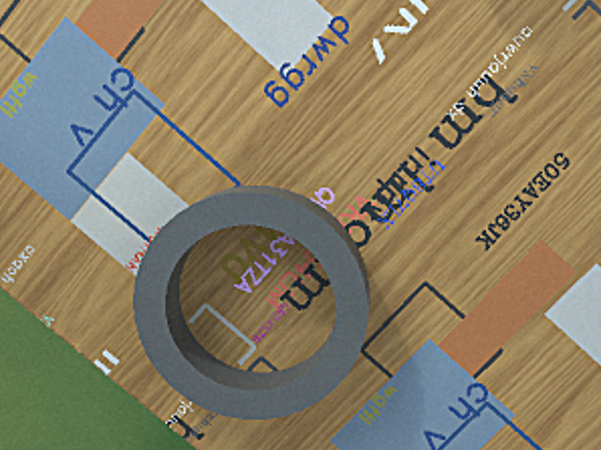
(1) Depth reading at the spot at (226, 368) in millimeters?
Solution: Maybe 389 mm.
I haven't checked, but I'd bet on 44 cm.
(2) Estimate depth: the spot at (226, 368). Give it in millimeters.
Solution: Approximately 389 mm.
